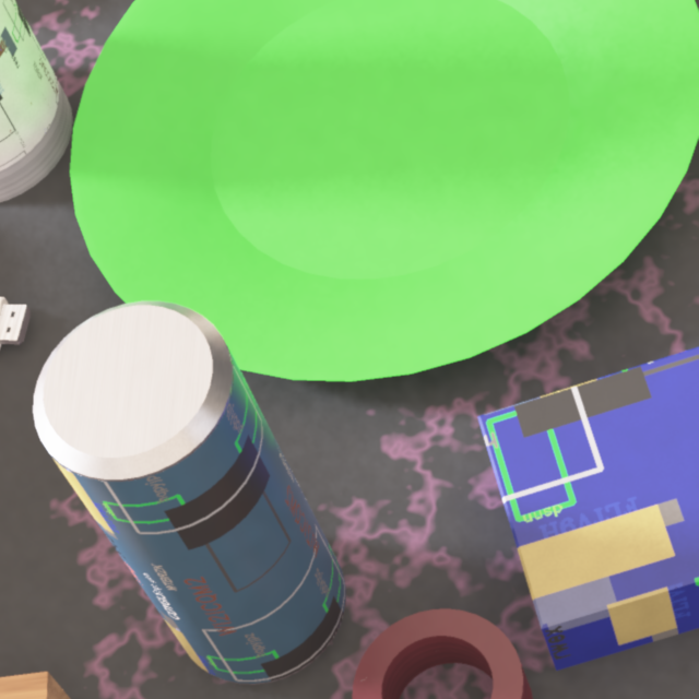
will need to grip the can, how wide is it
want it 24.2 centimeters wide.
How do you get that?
Depth ≈ 59.2 cm
Edges: (115, 547), (276, 440)
Span in the image = √((276 - 115)² + (547 - 440)²) = 193 px
Focal length ≈ 2220 px
Physical span = depth · span in the image / focal length = 59.2 · 193 / 2220 = 5.1 cm
